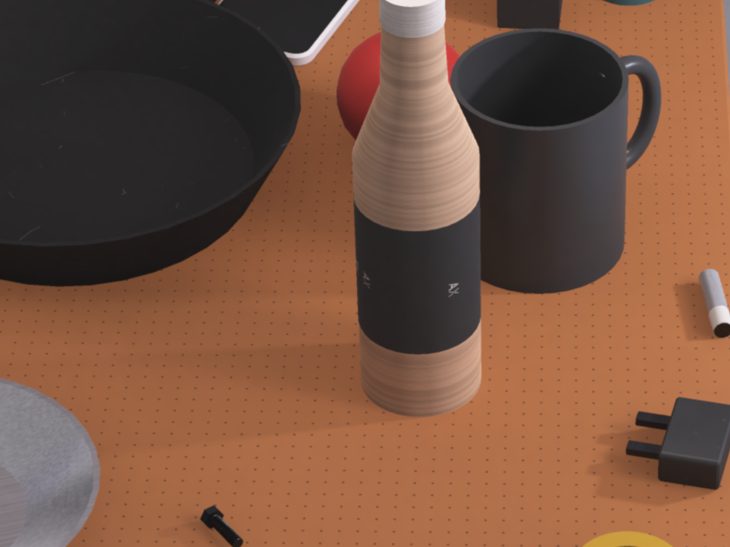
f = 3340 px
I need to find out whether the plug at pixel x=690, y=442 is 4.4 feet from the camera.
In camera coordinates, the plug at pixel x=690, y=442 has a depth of 5.2 feet.
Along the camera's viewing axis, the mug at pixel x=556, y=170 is 5.4 feet out.
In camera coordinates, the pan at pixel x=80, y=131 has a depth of 6 feet.
